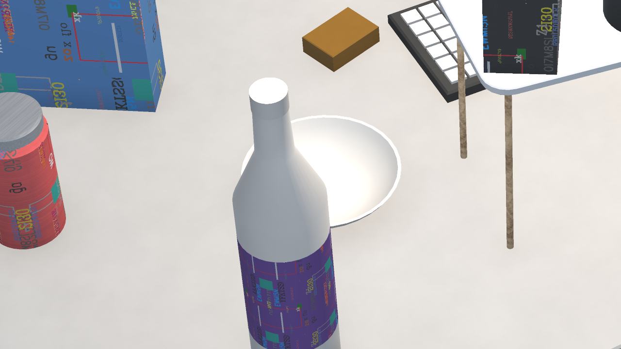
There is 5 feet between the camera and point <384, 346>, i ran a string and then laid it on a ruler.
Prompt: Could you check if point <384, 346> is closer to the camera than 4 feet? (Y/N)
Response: N

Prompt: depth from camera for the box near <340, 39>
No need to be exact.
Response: ~6 feet

